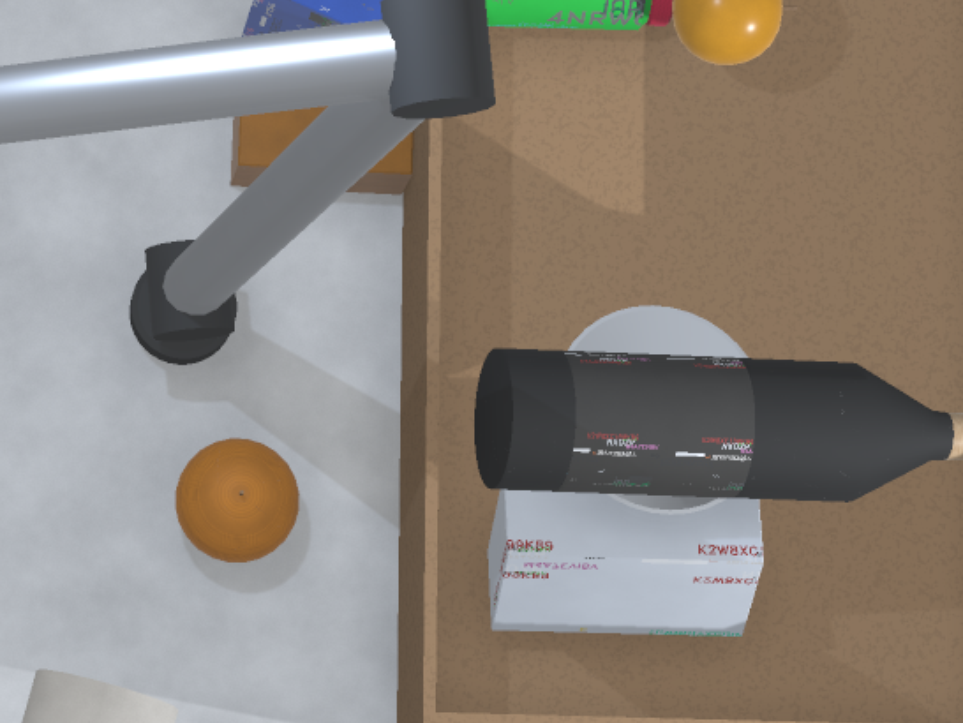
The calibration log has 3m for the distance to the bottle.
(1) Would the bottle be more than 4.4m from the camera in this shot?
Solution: no
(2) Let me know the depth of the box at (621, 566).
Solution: 3.1m
